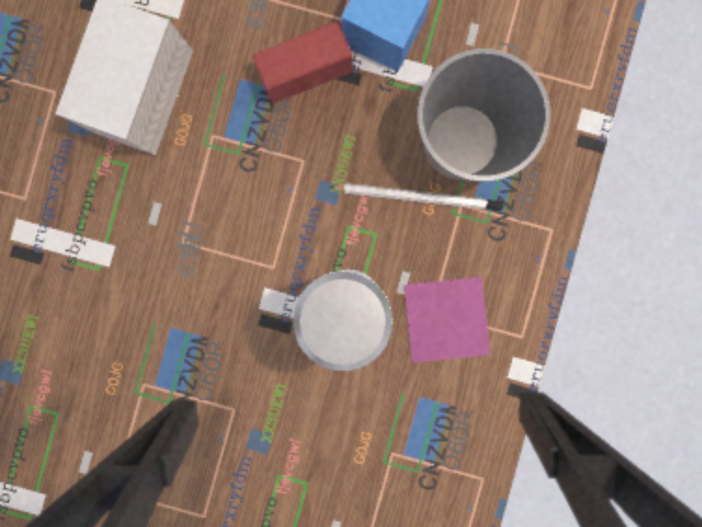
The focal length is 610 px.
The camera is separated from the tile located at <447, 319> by 17.8 inches.
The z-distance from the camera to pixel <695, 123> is 48.4 inches.
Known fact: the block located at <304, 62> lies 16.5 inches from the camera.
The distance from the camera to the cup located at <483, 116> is 17.7 inches.
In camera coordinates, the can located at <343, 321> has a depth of 12.7 inches.
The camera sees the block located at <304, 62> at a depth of 16.5 inches.
